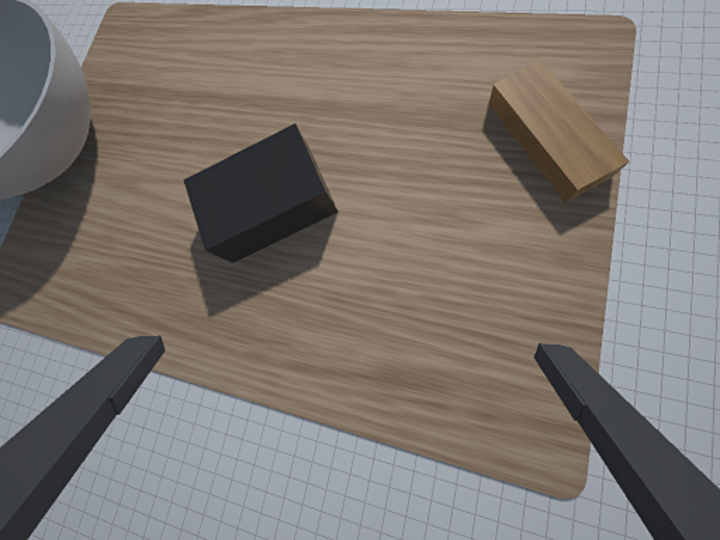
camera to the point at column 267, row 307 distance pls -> Looks like 19.8 centimeters.
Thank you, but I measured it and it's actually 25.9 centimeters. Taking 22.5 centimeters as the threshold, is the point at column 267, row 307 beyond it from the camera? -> Yes
